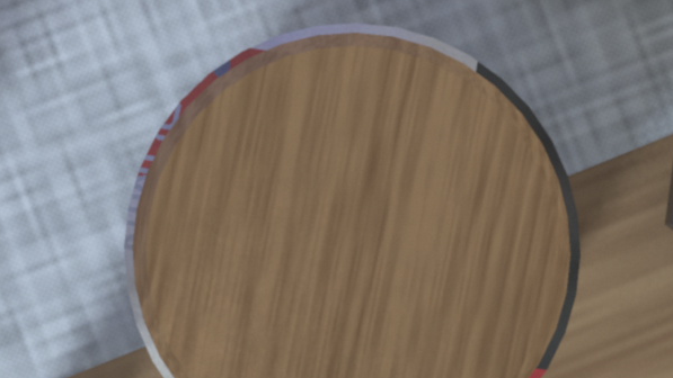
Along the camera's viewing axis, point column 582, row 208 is 53.9 centimetres out.
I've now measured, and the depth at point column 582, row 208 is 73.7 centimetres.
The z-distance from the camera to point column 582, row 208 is 73.7 centimetres.
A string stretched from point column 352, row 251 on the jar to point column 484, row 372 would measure 3.3 centimetres.
